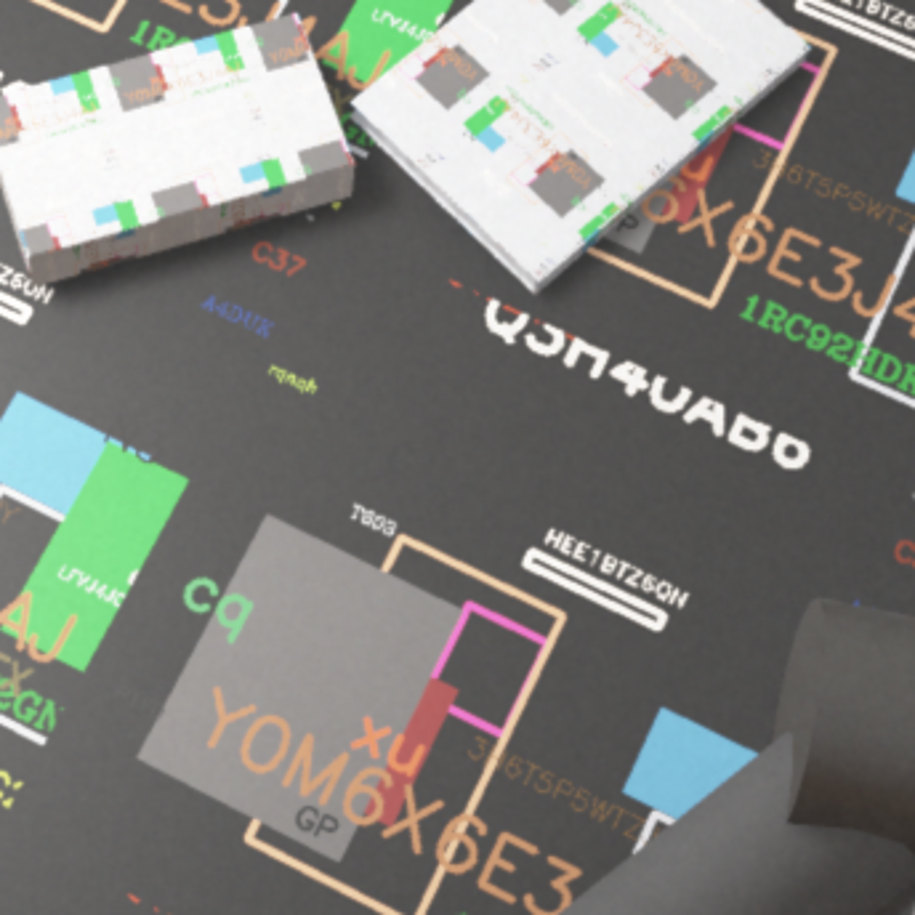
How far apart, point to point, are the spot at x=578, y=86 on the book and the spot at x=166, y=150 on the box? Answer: Roughly 22 centimeters in a straight line.
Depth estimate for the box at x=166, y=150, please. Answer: Its depth is about 134 centimeters.
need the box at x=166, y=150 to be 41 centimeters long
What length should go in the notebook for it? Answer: It's about 17 centimeters long.
